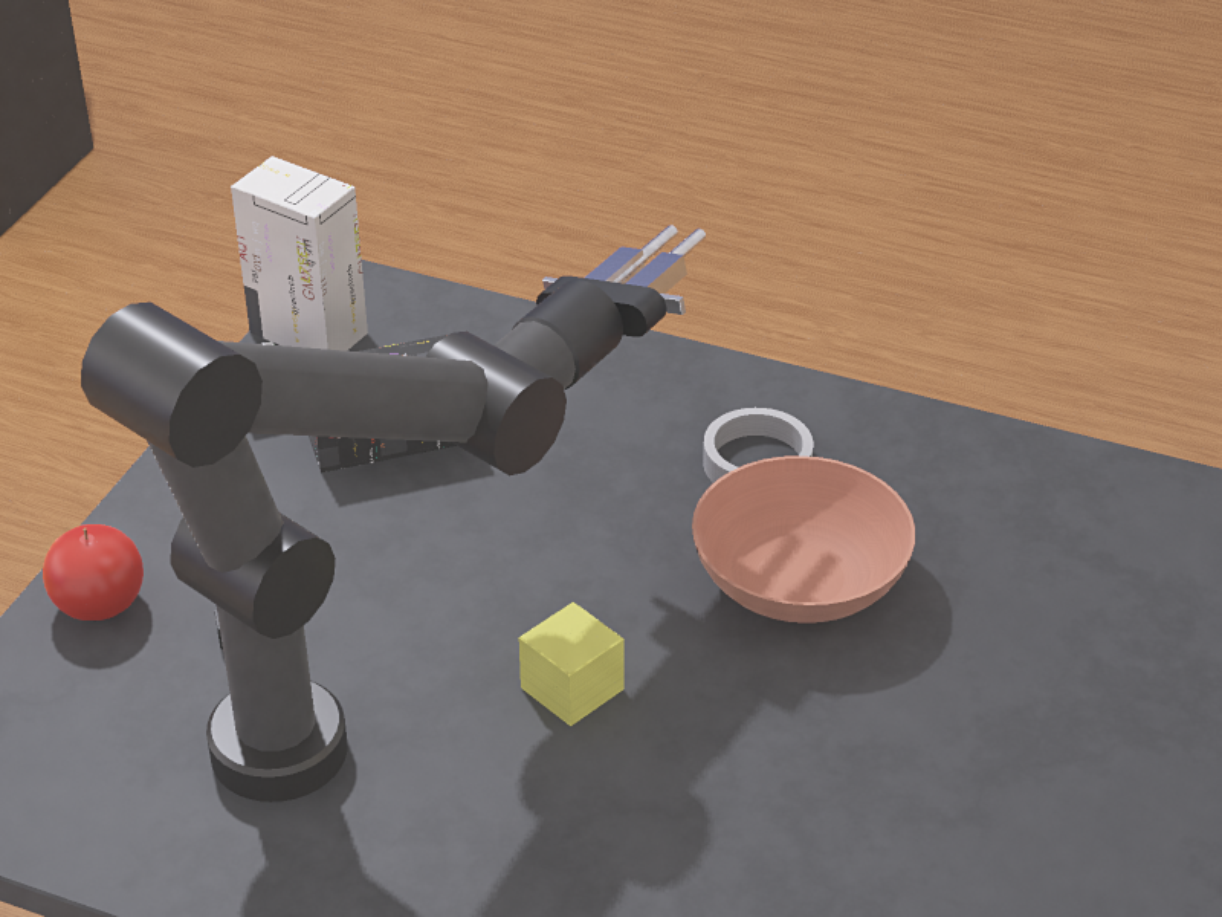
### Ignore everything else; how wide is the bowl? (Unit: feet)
The physical width of the bowl comes out to 0.6 feet.

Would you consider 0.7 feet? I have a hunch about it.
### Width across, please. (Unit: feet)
The bowl has a width of 0.6 feet.

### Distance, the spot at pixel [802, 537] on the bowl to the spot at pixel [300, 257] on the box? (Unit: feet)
The segment joining the spot at pixel [802, 537] on the bowl and the spot at pixel [300, 257] on the box has a length of 1.7 feet.

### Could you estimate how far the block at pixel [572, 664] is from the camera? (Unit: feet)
The camera sees the block at pixel [572, 664] at a depth of 5.8 feet.

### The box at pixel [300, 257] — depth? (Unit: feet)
Seen from the camera, the box at pixel [300, 257] lies at a depth of 6.8 feet.

